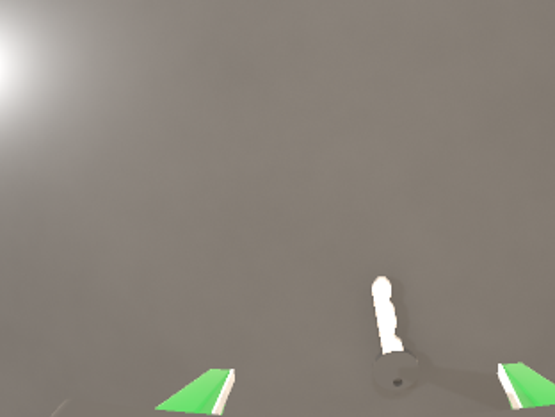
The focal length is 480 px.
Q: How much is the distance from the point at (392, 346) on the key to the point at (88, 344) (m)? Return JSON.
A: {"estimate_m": 0.134}
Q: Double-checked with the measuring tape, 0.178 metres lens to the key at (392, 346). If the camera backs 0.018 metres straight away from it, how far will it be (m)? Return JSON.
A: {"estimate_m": 0.196}
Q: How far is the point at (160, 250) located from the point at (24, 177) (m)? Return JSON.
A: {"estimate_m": 0.072}
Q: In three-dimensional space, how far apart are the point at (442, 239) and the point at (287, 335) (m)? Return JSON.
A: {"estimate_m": 0.071}
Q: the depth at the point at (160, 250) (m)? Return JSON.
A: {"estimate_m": 0.188}
